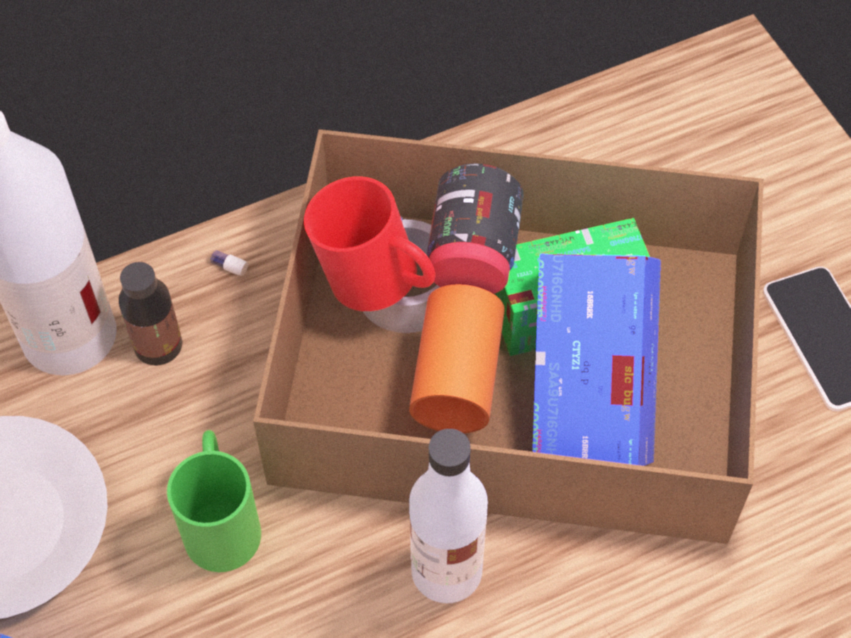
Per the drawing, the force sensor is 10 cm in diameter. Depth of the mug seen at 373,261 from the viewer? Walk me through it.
Real size ≈ 11.8 cm
Edges: (333, 183), (395, 303)
Size in pixels = √((395 − 333)² + (303 − 183)²) = 135 px
Focal length ≈ 1530 px
Depth = focal length × real size ÷ size in pixels = 1530 × 11.8 ÷ 135 = 133.7 cm
